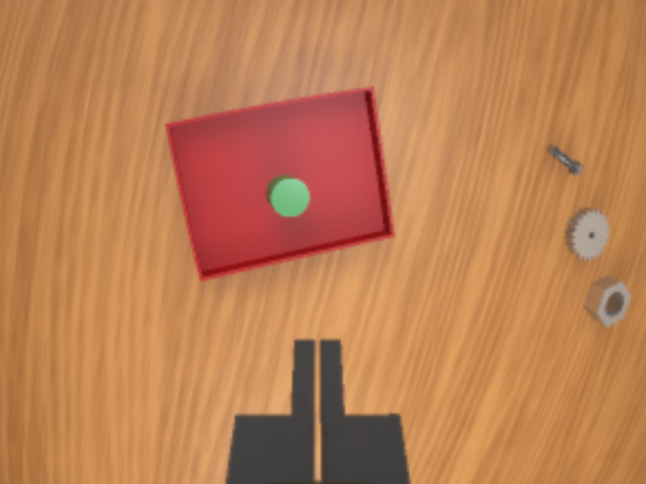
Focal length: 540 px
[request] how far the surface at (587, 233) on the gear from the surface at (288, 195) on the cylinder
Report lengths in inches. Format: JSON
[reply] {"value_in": 10.3}
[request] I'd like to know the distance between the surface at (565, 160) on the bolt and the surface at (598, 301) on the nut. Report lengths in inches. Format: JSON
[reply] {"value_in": 5.2}
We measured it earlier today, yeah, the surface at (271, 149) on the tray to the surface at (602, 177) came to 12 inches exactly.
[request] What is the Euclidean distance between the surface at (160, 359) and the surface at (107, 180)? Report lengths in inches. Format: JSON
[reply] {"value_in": 5.5}
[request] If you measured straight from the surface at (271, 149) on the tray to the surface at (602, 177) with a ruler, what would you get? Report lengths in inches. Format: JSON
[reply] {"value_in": 12}
